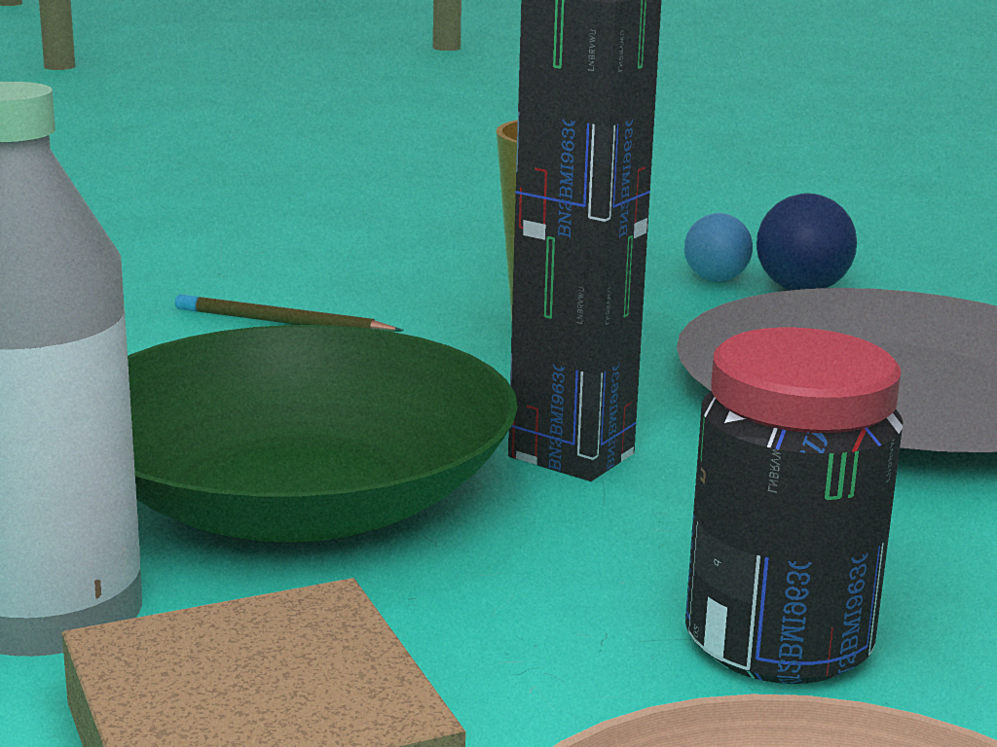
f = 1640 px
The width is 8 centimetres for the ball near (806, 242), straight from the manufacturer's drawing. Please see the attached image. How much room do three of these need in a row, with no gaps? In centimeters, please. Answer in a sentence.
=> Going by the figure you gave, it's 24 centimetres.
